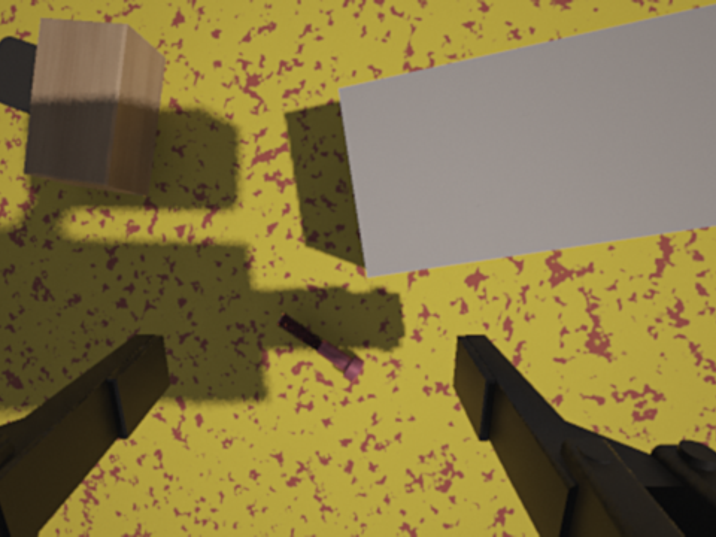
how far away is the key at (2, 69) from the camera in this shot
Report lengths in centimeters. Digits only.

14.4

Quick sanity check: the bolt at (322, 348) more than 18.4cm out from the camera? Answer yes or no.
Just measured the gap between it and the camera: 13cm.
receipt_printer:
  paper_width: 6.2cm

No.

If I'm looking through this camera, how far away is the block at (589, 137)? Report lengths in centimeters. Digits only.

9.1

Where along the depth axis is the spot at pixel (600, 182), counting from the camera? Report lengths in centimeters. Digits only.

9.1

